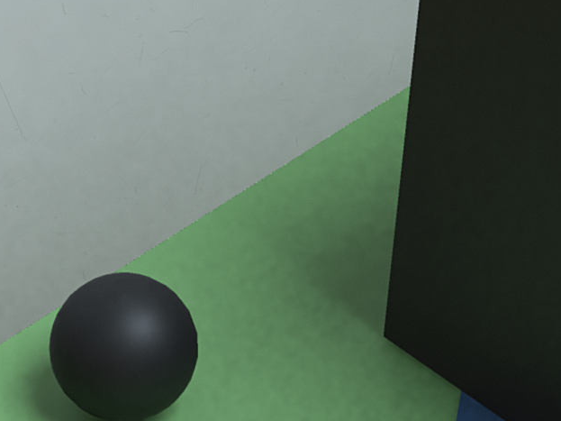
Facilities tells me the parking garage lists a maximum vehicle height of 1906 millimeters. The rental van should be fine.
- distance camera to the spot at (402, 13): 1100 millimeters.
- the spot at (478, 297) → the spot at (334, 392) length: 55 millimeters.
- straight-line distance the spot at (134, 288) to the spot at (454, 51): 109 millimeters.
